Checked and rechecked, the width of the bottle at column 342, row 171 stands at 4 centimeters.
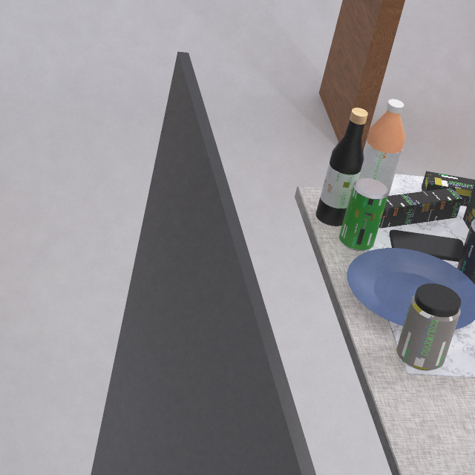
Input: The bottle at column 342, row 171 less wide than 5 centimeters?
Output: Yep.
